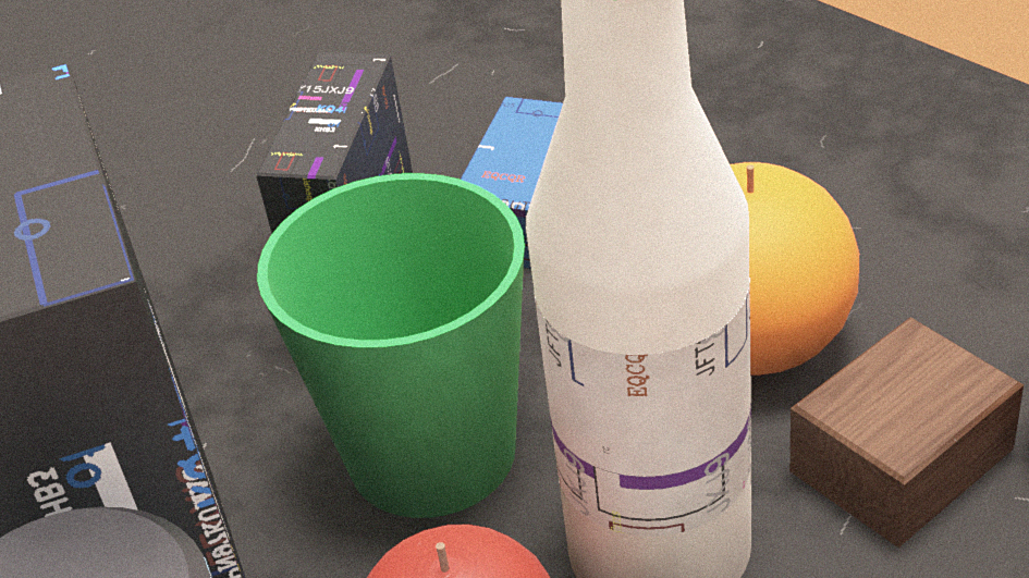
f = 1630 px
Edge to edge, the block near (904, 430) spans 6.9 cm.
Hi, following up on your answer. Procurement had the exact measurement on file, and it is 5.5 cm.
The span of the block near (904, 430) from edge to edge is 5.5 cm.
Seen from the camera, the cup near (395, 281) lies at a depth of 44.4 cm.
